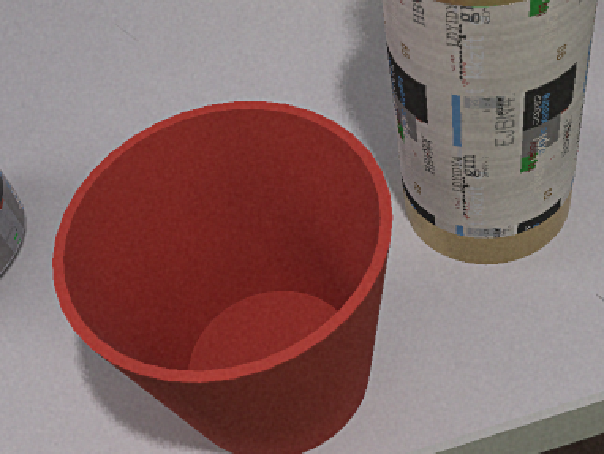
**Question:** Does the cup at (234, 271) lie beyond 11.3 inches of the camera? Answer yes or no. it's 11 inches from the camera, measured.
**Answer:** No

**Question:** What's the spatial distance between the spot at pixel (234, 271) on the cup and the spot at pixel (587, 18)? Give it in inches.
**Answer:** 4.9

